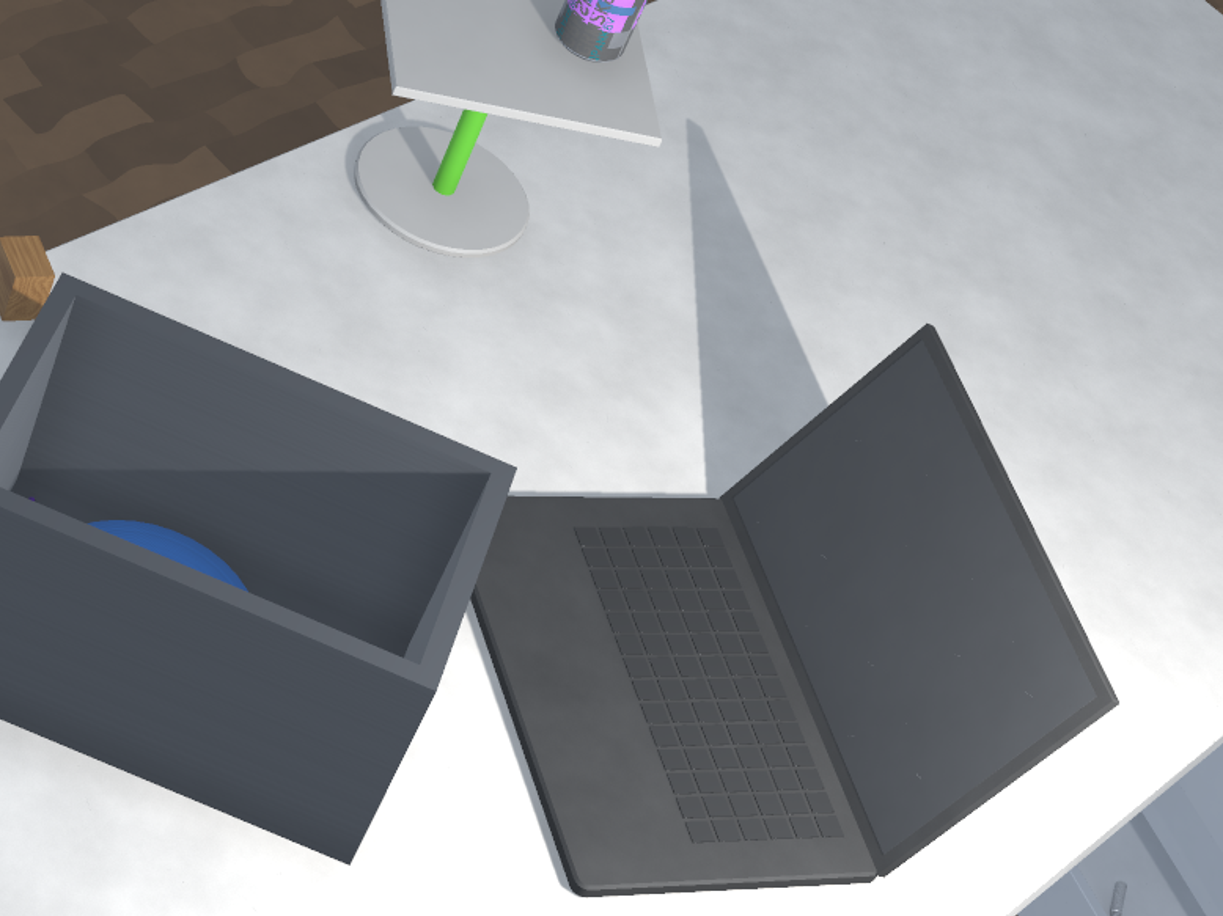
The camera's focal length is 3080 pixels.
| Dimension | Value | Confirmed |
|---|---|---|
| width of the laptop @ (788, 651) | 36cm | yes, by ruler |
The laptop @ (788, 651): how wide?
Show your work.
True size = 36.0 cm (from the question)
Answer: 36.0 cm
